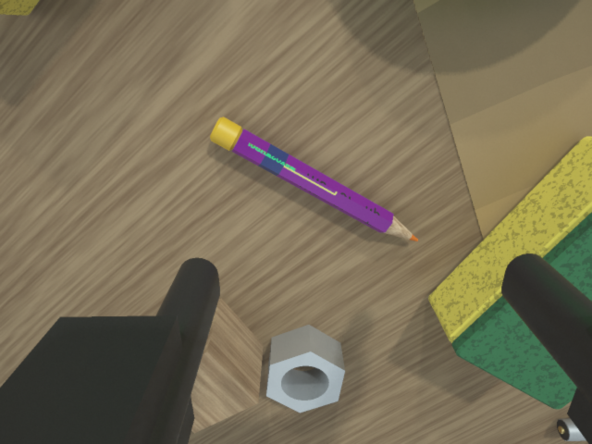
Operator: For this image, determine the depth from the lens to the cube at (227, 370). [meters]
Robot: 0.149 meters
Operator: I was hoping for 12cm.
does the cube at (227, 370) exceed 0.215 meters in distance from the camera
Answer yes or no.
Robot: no
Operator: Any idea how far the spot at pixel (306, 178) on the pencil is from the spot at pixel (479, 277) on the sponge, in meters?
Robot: 0.076 meters
